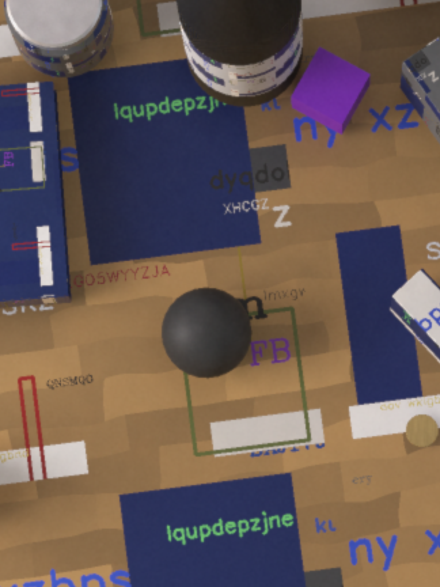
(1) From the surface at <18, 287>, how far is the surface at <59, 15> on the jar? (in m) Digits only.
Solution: 0.2
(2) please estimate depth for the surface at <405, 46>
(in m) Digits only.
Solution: 2.81
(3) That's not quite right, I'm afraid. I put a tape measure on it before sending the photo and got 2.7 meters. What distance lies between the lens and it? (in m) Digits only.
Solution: 2.7
